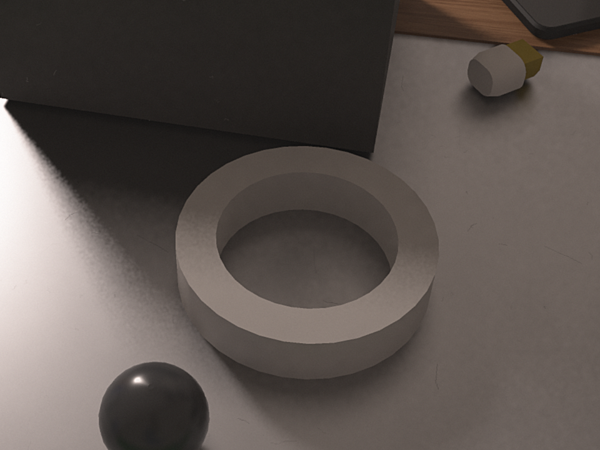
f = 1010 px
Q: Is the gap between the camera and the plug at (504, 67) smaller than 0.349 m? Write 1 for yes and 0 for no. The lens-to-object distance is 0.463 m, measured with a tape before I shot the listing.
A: 0
